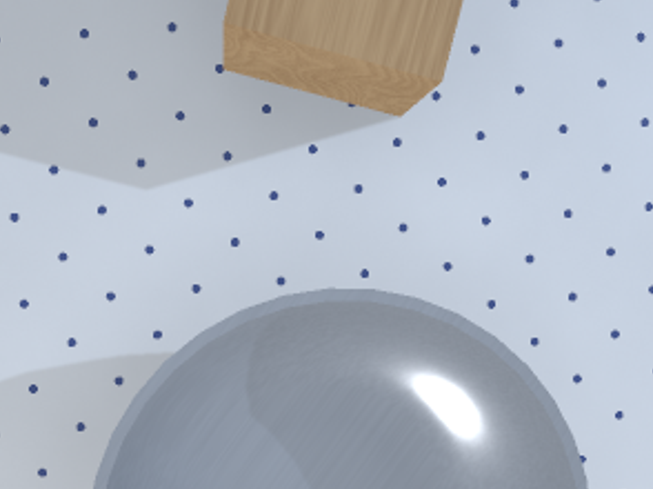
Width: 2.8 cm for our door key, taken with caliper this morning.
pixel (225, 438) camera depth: 16.3 cm
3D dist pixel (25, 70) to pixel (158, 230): 5.7 cm
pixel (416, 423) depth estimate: 17.2 cm
